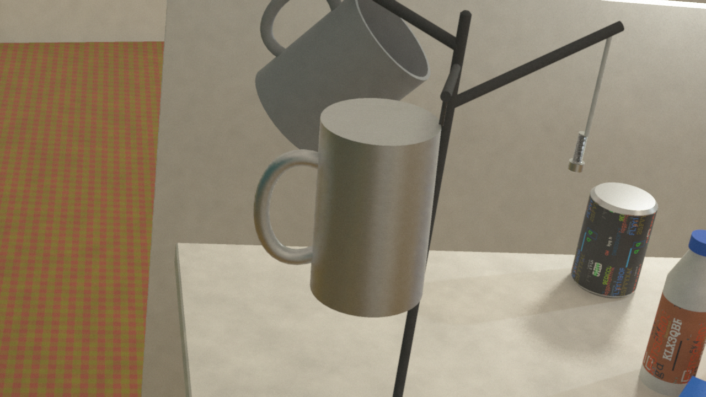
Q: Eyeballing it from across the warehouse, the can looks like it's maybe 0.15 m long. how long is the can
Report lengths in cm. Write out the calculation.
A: Depth ~ 134.2 cm
Endpoints: (600, 296), (627, 185)
Size in the image = sqrt((627 - 600)**2 + (296 - 185)**2) = 114 px
Focal length ~ 1220 px
Physical size = depth * size in the image / focal length = 134.2 * 114 / 1220 = 12.5 cm
